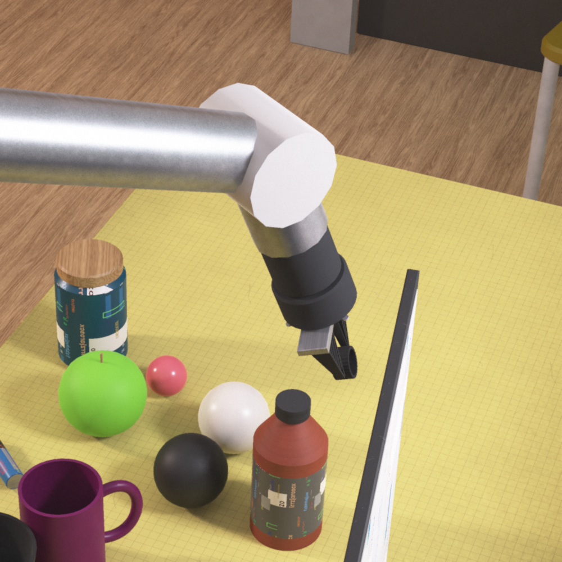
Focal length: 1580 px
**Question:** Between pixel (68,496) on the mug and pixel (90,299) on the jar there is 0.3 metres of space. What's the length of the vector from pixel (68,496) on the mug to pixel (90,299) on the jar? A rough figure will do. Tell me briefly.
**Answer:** Using the given value, 0.3 metres.

